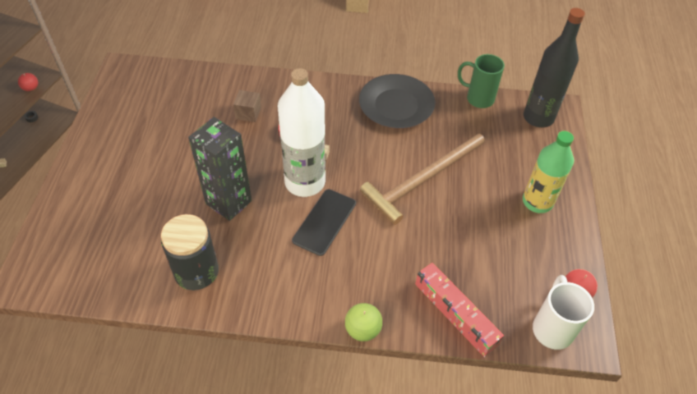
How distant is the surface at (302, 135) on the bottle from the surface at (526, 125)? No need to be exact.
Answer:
The distance from the surface at (302, 135) on the bottle to the surface at (526, 125) is 0.59 metres.
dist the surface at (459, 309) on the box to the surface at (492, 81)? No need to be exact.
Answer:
The 3D distance between the surface at (459, 309) on the box and the surface at (492, 81) comes to 0.58 metres.
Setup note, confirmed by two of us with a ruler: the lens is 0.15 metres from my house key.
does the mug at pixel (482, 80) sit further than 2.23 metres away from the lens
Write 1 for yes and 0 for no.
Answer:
0
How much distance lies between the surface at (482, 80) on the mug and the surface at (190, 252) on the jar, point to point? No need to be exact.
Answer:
The 3D distance between the surface at (482, 80) on the mug and the surface at (190, 252) on the jar comes to 0.78 metres.
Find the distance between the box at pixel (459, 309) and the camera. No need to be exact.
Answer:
Relative to the camera, the box at pixel (459, 309) sits at a depth of 1.2 metres.
